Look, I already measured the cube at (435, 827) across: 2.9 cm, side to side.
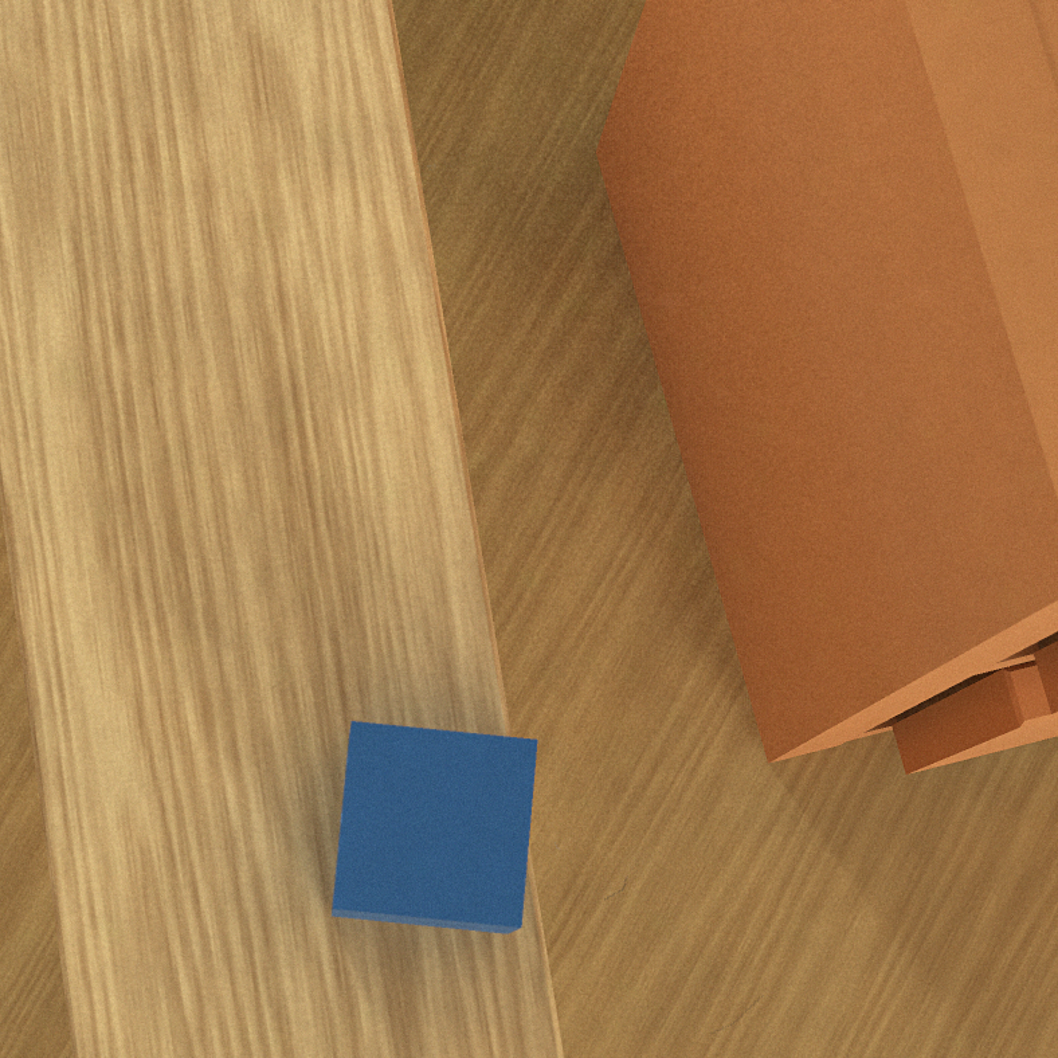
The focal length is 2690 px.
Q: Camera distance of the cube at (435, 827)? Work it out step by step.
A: True size = 2.9 cm (your figure)
Endpoints: (342, 818), (527, 837)
Size in pixels = √((527 - 342)² + (837 - 818)²) = 186 px
Distance = focal length × true size / size in pixels = 2690 × 2.9 / 186 = 41.9 cm
